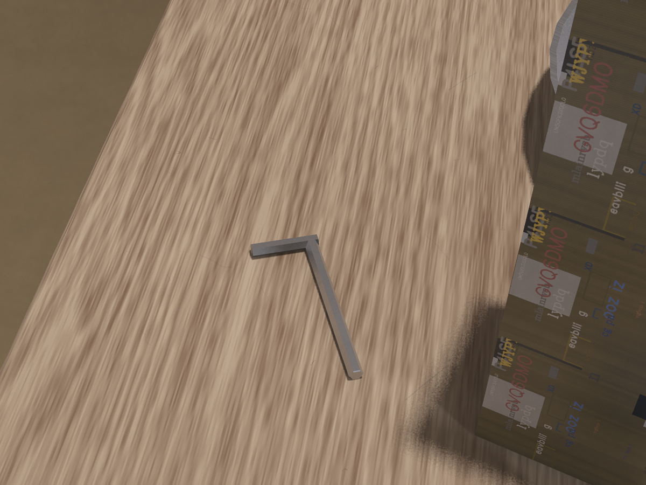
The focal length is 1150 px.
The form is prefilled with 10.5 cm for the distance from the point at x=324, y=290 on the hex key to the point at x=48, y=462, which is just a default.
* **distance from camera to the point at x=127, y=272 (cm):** 46.4
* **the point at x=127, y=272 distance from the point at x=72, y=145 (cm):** 112
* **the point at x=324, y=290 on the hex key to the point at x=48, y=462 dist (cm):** 12.5
